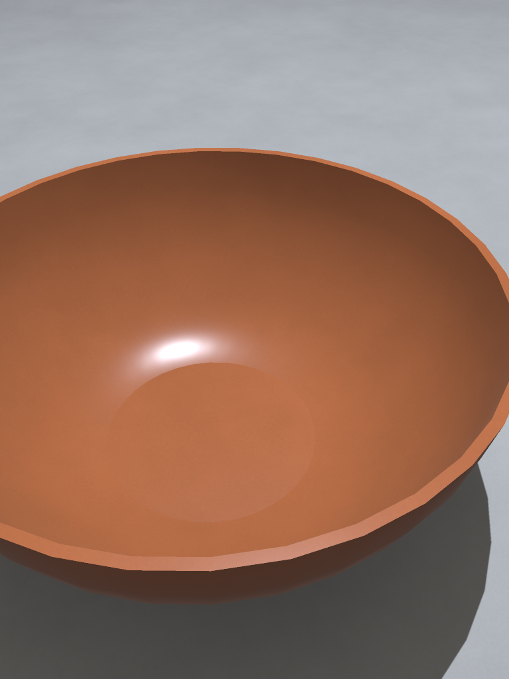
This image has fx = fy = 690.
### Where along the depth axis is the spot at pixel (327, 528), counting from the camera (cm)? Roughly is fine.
20 centimetres.

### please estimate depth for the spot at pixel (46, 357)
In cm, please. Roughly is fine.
25 centimetres.

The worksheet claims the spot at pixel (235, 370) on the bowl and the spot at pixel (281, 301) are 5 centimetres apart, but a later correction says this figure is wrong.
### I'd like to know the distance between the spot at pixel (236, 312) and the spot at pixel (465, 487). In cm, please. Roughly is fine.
11 centimetres.

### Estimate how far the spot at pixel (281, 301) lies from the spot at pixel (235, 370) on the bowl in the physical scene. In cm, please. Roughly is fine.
3 centimetres.

